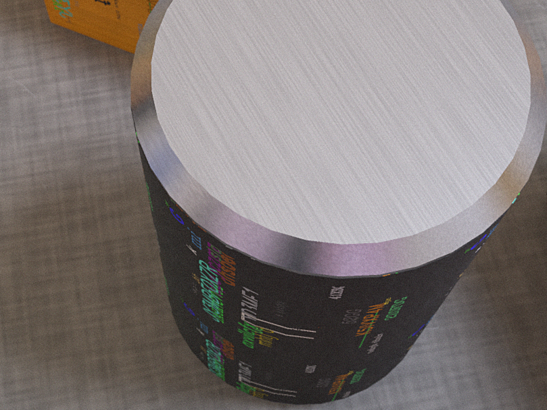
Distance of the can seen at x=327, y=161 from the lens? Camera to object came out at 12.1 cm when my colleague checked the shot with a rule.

12.1 cm

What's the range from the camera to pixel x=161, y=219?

13.8 cm

